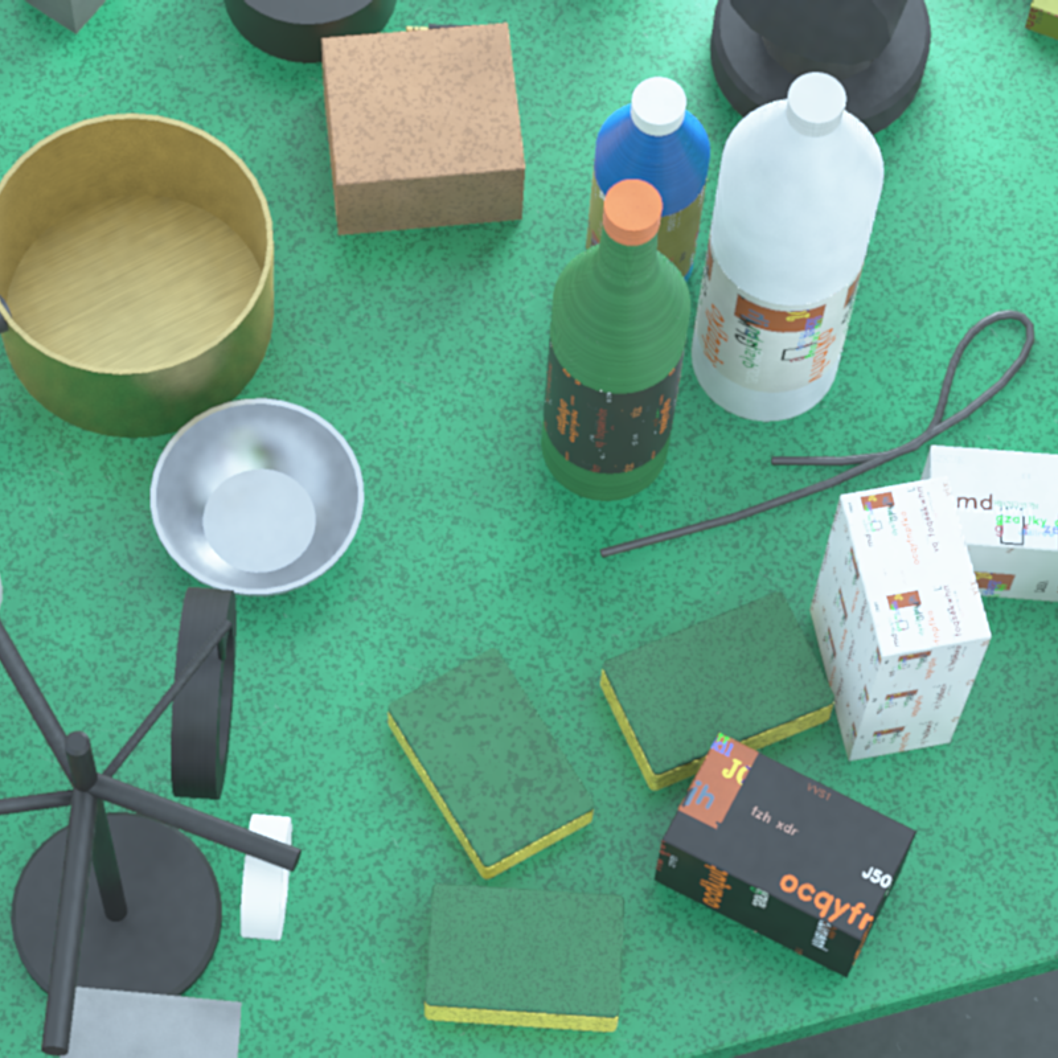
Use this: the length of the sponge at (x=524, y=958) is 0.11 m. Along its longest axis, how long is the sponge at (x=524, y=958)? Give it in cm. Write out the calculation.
True span = 11.0 cm (given)
Answer: 11.0 cm
